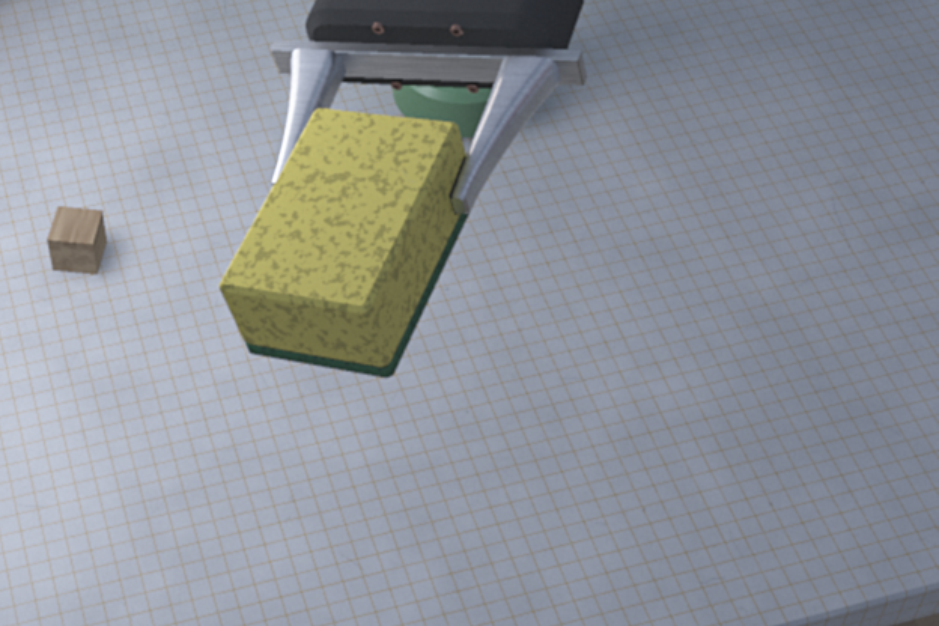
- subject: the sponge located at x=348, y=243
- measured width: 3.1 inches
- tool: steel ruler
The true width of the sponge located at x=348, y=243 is 3.1 inches.
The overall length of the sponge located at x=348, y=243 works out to 4.4 inches.
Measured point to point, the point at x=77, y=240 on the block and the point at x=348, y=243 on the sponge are 15.1 inches apart.
